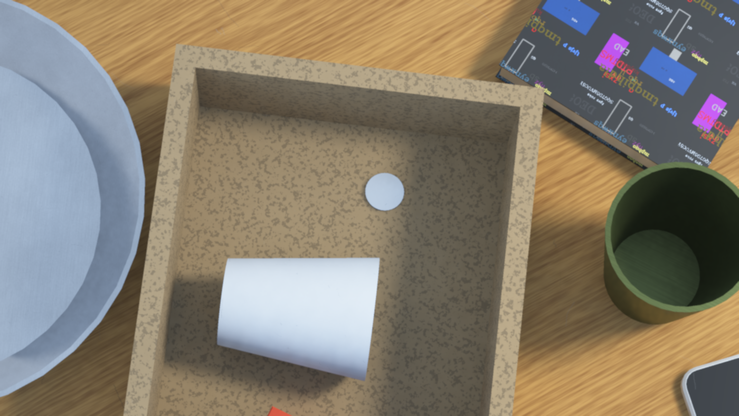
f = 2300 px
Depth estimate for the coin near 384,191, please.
1.29 m
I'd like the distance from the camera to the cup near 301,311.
1.21 m
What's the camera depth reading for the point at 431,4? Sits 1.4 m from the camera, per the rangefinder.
1.4 m
